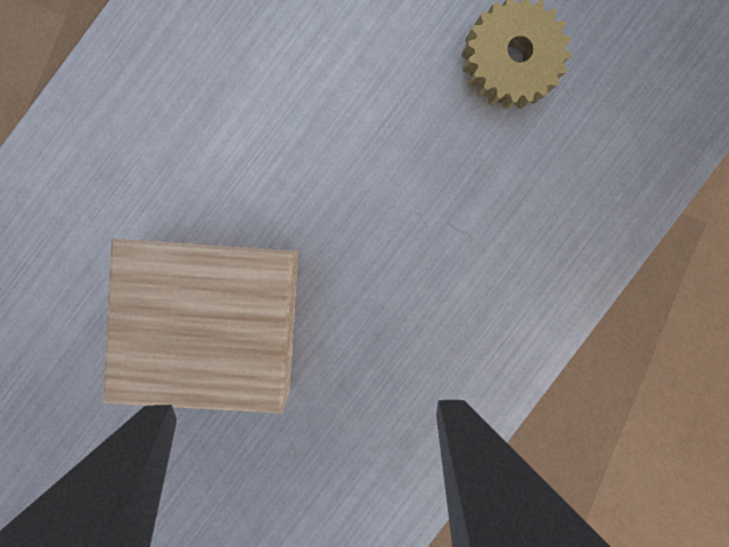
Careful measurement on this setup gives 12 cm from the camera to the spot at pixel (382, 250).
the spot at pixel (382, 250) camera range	12 cm
